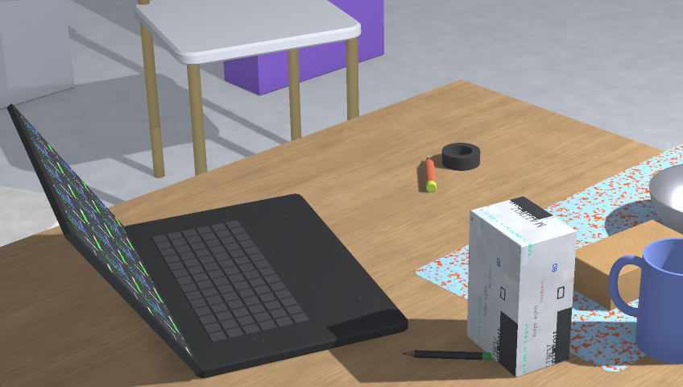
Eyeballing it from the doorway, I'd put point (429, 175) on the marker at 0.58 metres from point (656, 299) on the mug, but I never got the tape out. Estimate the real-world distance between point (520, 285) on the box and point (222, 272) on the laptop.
about 0.4 metres

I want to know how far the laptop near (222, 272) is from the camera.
about 1.55 metres

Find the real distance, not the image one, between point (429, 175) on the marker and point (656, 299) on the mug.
about 0.48 metres

